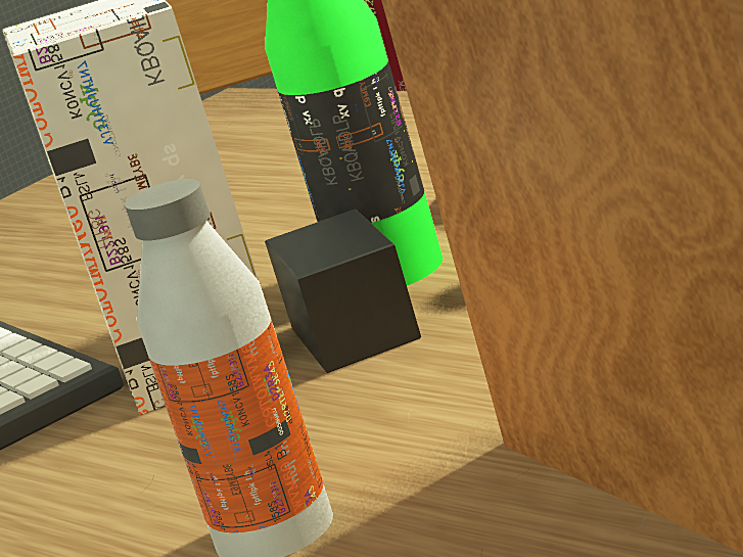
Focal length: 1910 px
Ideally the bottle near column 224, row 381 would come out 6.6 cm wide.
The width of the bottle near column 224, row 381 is 4.9 cm.
